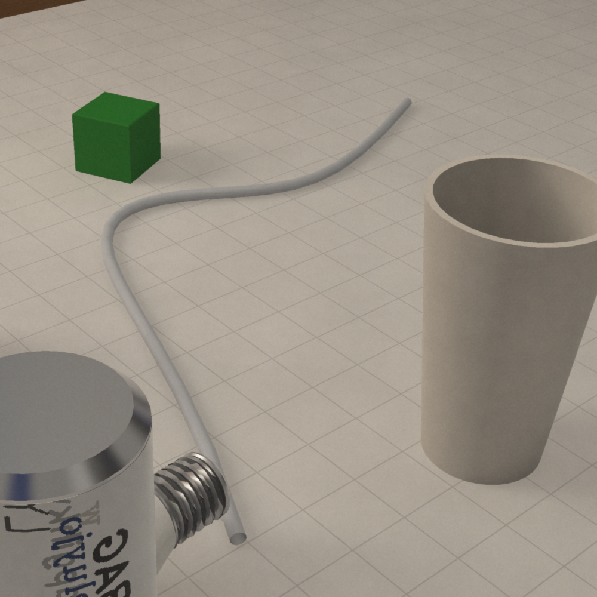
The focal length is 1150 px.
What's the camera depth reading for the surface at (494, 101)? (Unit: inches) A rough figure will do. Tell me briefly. Around 30 inches.
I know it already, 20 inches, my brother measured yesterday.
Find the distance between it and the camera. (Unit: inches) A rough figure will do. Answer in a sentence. The answer is 20 inches.
